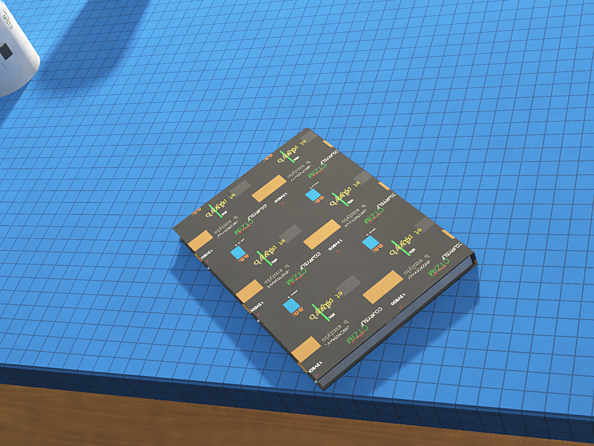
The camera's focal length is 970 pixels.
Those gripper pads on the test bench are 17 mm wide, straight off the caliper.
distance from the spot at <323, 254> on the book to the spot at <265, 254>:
42 mm
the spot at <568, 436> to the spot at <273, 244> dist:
230 mm
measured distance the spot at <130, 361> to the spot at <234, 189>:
146 mm
